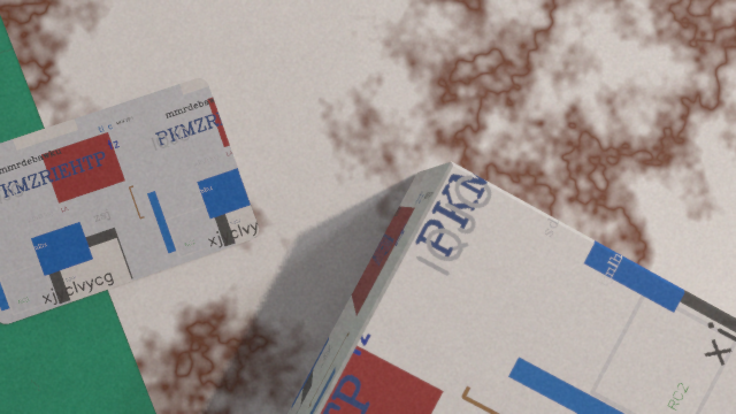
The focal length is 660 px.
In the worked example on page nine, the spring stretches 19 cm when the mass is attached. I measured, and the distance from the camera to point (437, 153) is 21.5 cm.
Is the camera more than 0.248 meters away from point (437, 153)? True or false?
false
